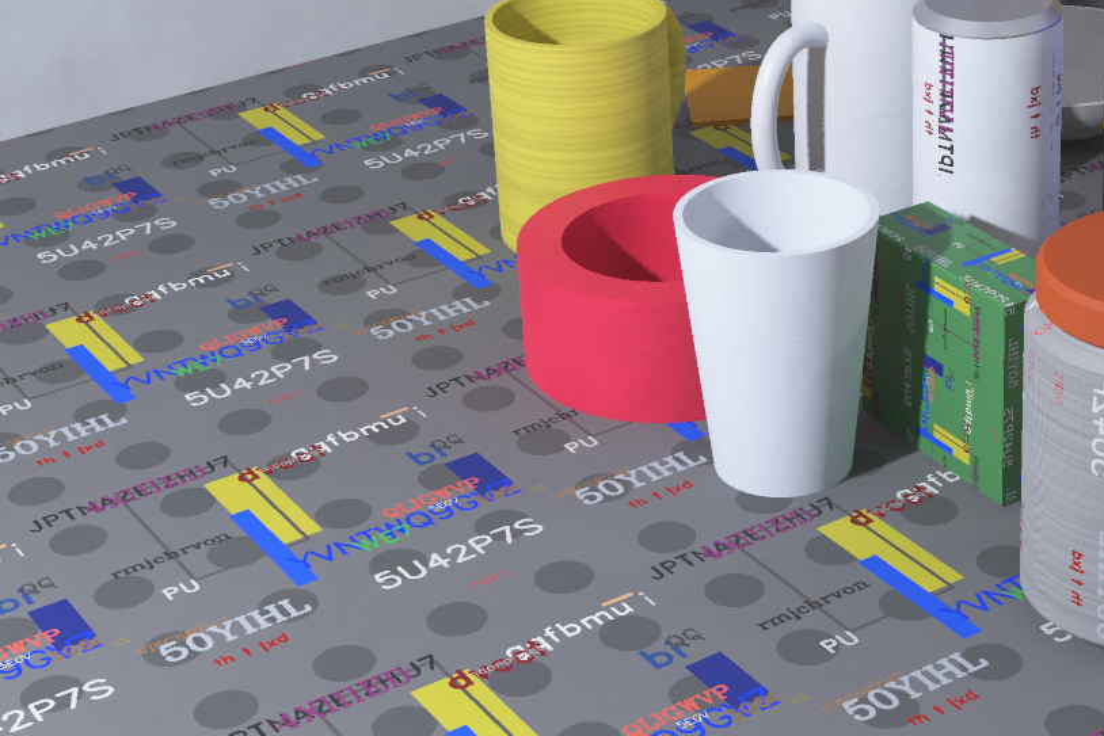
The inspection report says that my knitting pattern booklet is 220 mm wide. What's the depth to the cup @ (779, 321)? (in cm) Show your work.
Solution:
True size ~ 5.8 cm
Endpoints: (694, 347), (867, 318)
Size in pixels = sqrt((867 - 694)**2 + (347 - 318)**2) = 175 px
Focal length ~ 2550 px
Distance from the camera = focal length * true size / size in pixels = 2550 * 5.8 / 175 = 84.5 cm
